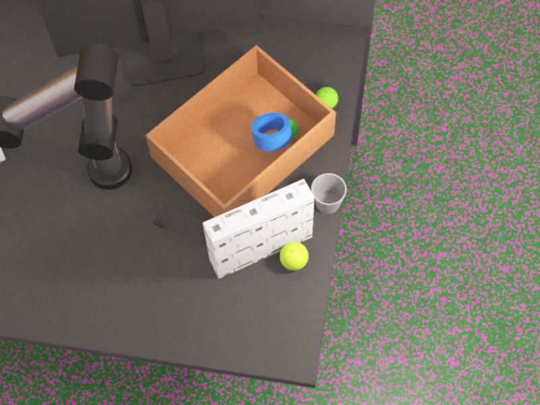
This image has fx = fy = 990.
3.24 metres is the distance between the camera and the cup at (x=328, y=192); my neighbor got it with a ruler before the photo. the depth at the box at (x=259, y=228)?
2.93 metres

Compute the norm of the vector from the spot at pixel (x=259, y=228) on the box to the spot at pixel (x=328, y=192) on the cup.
0.4 metres

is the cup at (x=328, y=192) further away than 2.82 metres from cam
Yes

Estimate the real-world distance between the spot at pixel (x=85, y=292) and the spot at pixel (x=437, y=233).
1.62 metres

